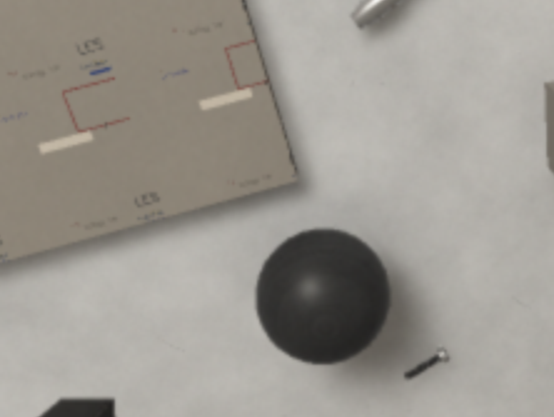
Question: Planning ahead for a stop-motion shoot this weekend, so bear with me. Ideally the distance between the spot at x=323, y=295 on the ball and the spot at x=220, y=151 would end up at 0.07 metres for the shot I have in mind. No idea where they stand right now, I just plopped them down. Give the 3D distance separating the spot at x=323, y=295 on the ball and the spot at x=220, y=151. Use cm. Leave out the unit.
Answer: 7.5

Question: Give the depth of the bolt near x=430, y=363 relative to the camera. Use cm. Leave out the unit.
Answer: 42

